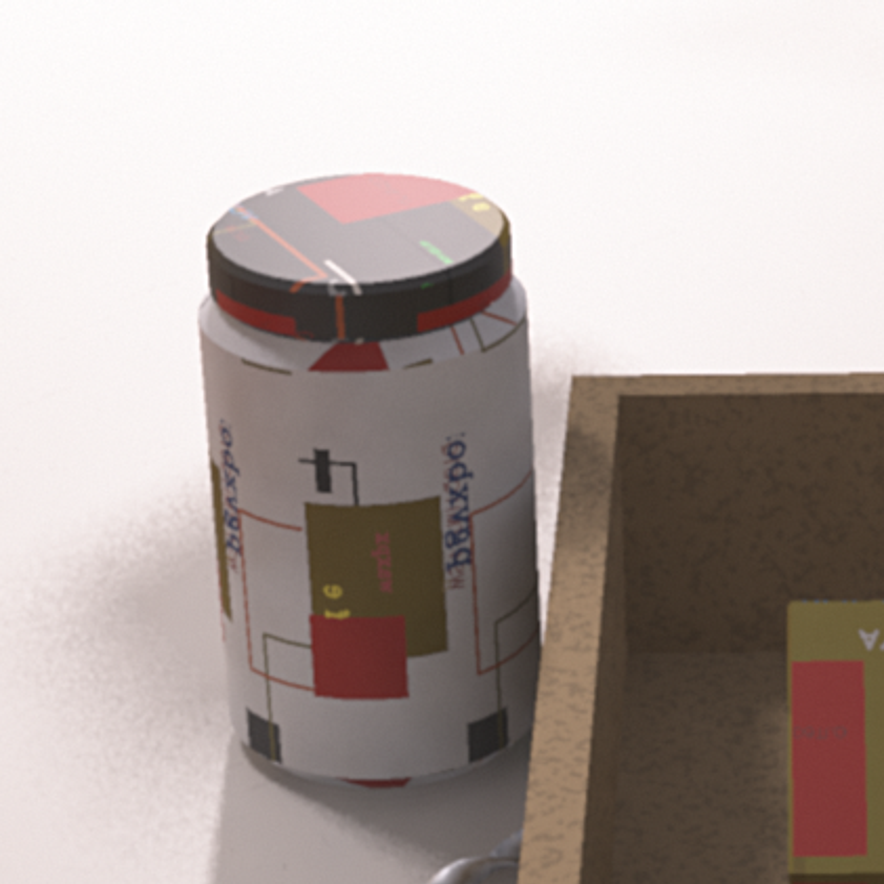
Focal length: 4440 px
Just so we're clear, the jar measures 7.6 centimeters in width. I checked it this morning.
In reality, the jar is 7.6 centimeters wide.
